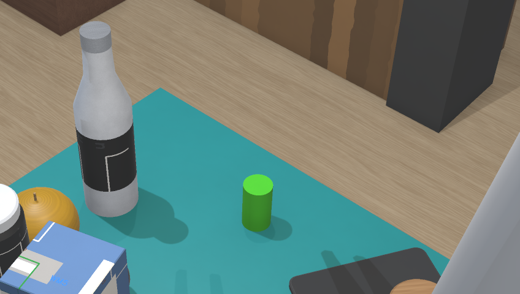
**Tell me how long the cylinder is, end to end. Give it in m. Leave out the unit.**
0.064

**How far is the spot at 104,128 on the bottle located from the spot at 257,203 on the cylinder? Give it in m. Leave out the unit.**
0.18

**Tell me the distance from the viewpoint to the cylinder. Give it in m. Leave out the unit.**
0.978

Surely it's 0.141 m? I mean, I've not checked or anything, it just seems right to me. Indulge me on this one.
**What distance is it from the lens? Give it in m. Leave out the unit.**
0.978

